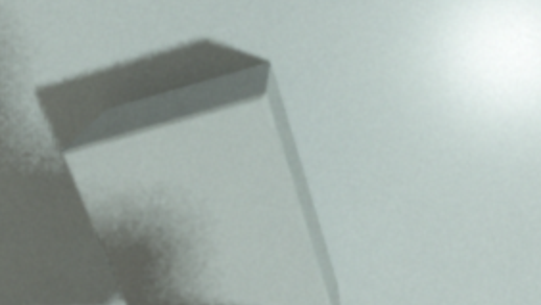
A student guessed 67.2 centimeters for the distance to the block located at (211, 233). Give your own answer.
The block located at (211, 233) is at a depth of 10.6 centimeters.
